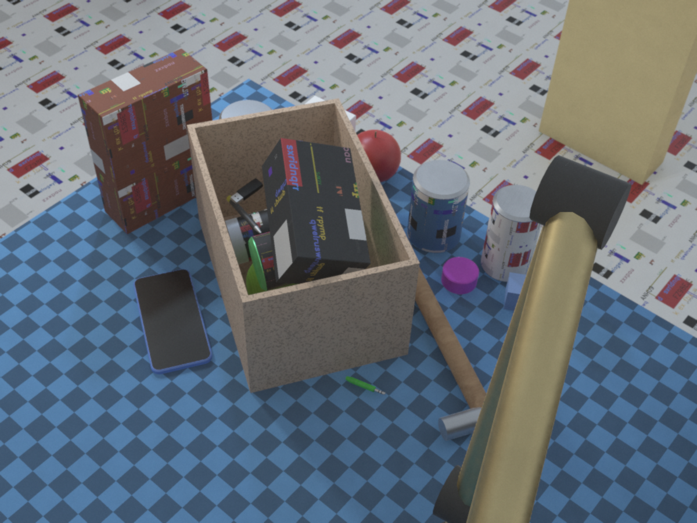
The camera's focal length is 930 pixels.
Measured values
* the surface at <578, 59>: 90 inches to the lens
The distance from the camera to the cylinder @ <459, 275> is 43 inches.
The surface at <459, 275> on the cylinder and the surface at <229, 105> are 16 inches apart.
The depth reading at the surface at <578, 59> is 90 inches.
